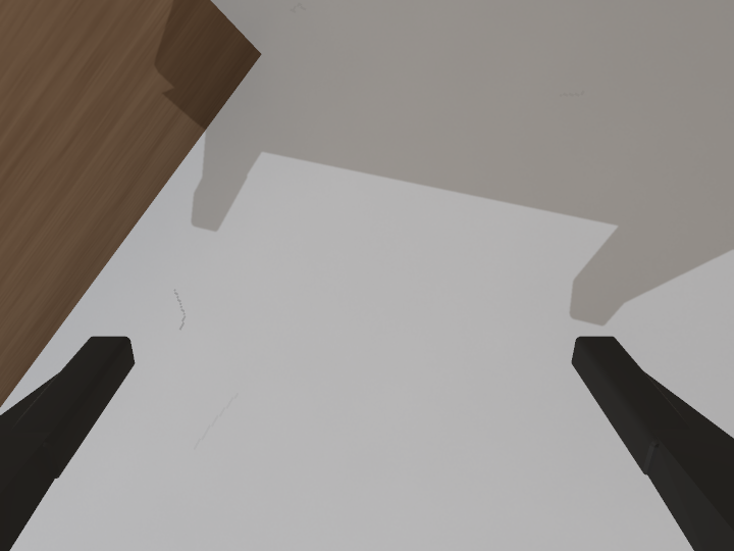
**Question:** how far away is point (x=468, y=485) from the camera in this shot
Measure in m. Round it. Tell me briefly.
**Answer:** The camera sees point (x=468, y=485) at a depth of 0.14 metres.

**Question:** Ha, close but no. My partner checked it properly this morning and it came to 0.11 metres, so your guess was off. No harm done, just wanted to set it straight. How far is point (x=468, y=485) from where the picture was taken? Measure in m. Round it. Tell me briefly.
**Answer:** In camera coordinates, point (x=468, y=485) has a depth of 0.11 metres.

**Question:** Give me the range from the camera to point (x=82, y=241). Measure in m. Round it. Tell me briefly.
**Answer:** In camera coordinates, point (x=82, y=241) has a depth of 0.12 metres.

